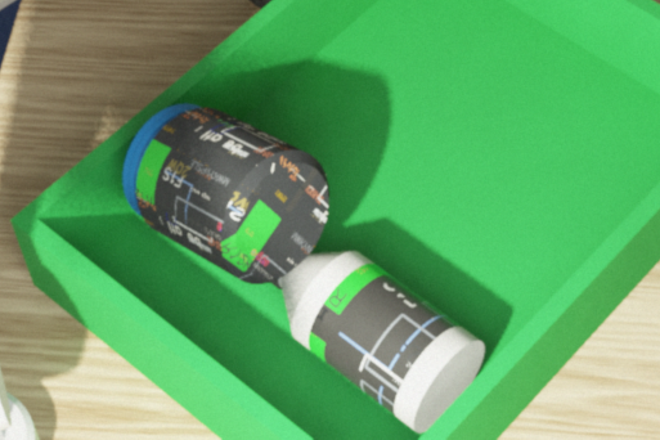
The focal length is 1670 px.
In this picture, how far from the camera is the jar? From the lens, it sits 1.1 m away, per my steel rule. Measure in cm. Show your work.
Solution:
Depth = 110.0 cm, as given
So the depth is 110.0 cm.
